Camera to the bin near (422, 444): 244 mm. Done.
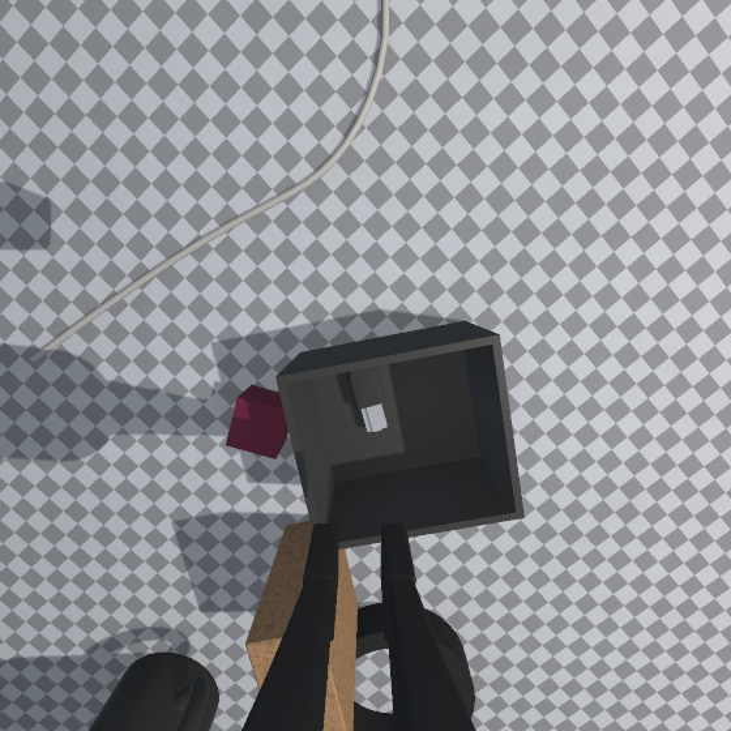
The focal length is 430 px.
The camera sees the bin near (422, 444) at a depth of 244 mm.
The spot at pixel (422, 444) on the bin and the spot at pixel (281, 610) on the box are 109 mm apart.
